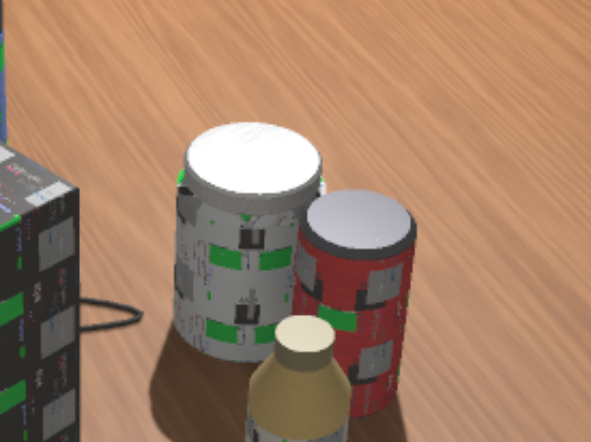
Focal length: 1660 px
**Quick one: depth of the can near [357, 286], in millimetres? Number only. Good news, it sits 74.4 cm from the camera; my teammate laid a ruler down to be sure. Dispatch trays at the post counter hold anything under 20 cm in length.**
744

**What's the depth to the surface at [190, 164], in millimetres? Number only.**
782

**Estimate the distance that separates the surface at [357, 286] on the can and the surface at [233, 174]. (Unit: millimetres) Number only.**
83

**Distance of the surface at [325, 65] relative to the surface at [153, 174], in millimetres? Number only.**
172

